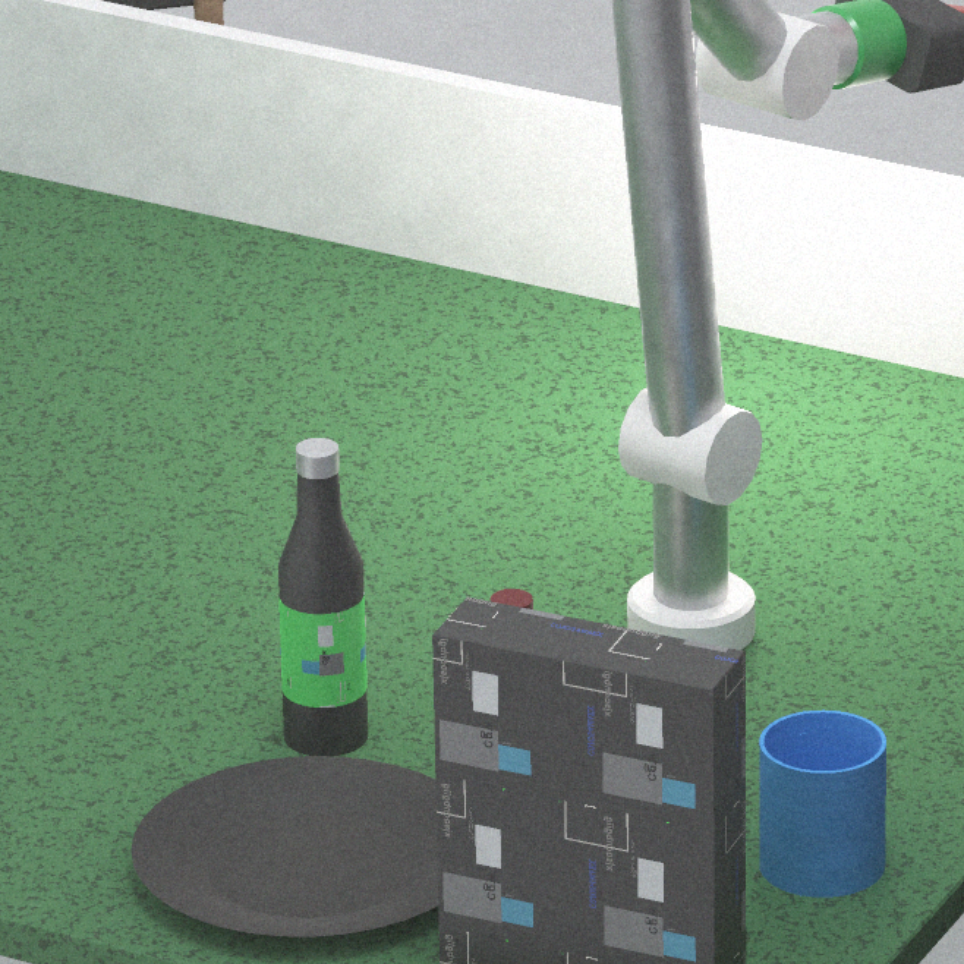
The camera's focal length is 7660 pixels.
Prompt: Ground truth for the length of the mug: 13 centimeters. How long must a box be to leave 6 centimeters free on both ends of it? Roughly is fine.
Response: 25 centimeters

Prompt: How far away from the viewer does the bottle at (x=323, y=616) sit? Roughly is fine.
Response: 529 centimeters

